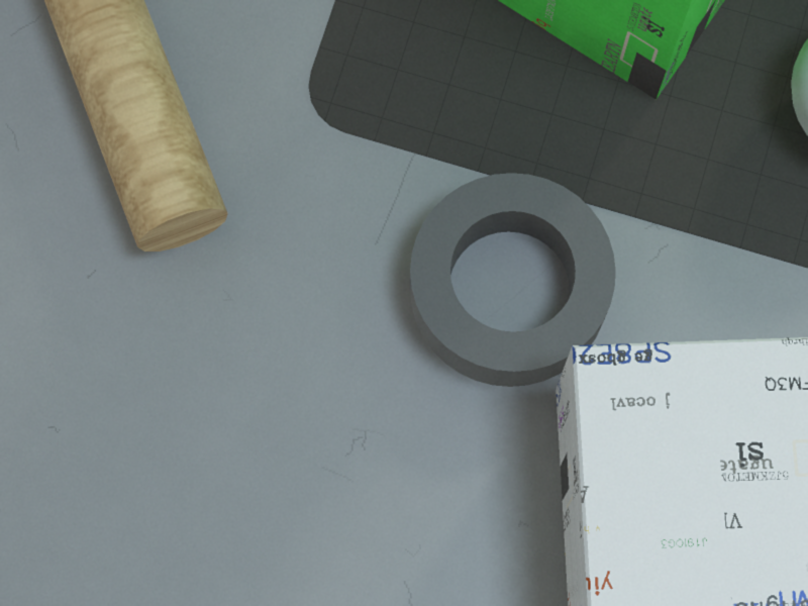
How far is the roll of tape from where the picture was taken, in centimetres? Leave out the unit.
48.3
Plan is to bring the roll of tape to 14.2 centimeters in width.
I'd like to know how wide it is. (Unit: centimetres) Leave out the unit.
5.2
